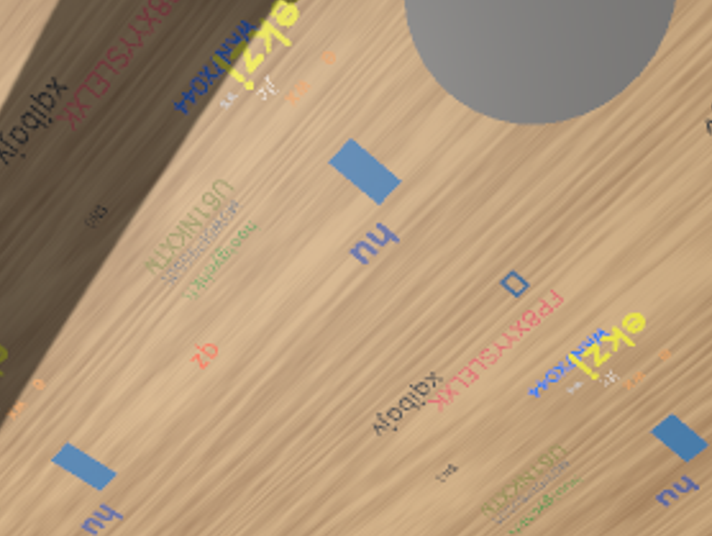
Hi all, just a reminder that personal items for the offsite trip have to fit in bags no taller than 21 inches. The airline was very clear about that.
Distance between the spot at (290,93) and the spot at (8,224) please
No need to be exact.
5 inches or so.

